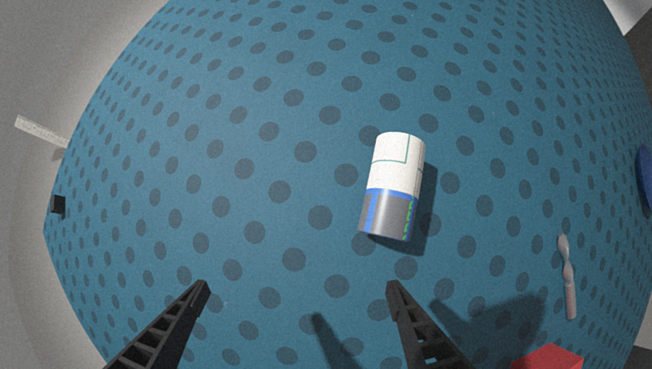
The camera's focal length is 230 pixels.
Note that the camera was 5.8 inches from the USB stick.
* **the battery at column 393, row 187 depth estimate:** 4.9 inches
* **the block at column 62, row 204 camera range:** 7.3 inches
